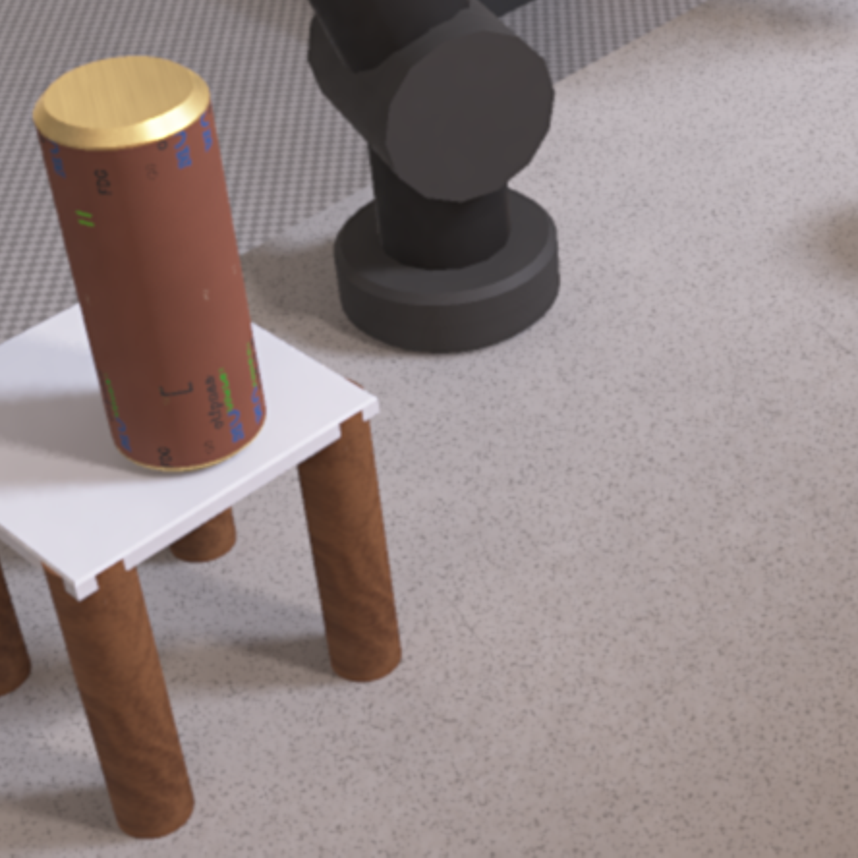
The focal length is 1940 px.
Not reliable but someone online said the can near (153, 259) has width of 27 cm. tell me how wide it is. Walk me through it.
Depth: about 61.8 cm
Opposite edges: (73, 283), (236, 243)
Size in pixels = sqrt((236 - 73)^2 + (283 - 243)^2) = 168 px
Real size = depth * size in pixels / focal length = 61.8 * 168 / 1940 = 5.4 cm
